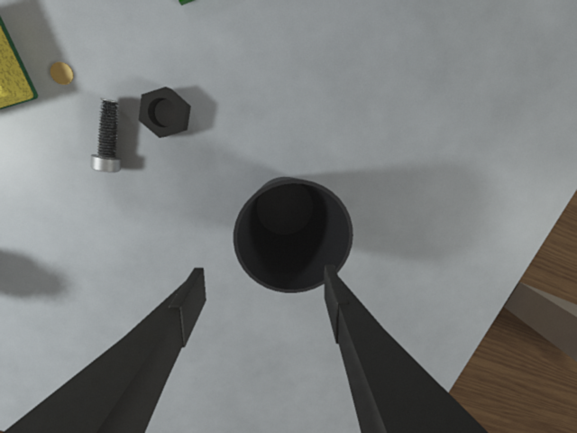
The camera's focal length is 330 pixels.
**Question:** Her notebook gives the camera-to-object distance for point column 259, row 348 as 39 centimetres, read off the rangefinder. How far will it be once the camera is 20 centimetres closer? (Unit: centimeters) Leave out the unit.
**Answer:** 19

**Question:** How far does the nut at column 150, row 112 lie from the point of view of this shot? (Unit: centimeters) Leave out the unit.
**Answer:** 29.8

